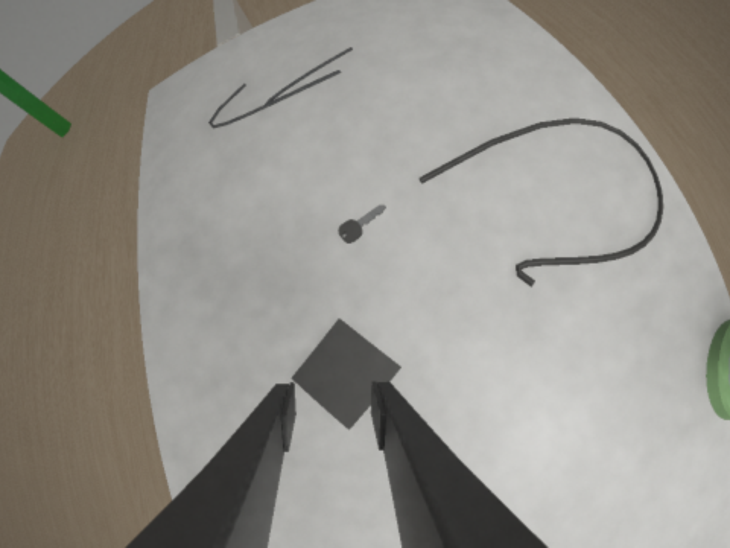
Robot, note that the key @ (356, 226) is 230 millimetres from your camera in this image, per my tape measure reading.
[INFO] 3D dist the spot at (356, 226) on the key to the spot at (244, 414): 151 millimetres.
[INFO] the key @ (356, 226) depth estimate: 230 millimetres.
